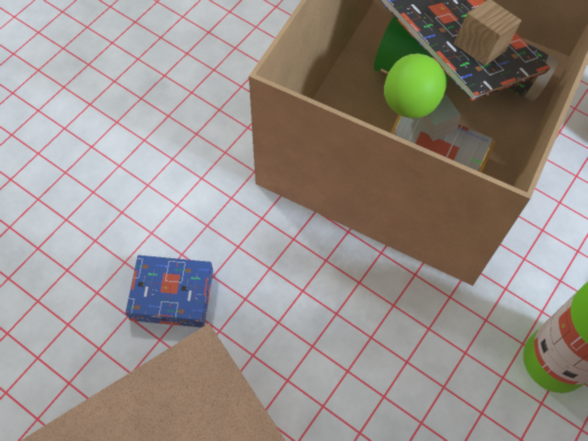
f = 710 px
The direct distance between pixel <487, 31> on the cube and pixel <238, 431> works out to 50.4 centimeters.
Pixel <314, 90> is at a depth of 96.1 centimeters.
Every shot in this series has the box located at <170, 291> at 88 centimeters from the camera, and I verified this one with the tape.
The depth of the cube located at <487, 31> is 84.2 centimeters.
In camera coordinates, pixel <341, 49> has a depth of 107.8 centimeters.
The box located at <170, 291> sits 88 centimeters from the camera.
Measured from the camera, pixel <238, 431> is 77.4 centimeters away.
